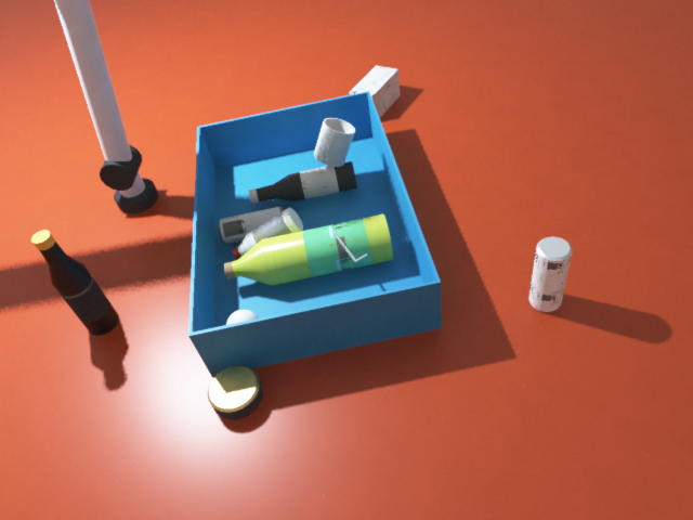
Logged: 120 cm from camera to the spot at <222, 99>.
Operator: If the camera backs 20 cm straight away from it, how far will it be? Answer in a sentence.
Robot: That comes to 140 cm.
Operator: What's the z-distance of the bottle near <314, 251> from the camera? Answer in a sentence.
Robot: The camera is 76.8 cm from the bottle near <314, 251>.
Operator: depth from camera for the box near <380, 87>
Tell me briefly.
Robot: Depth: 103.8 cm.
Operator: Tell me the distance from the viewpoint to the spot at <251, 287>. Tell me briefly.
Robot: 81.6 cm from the camera.
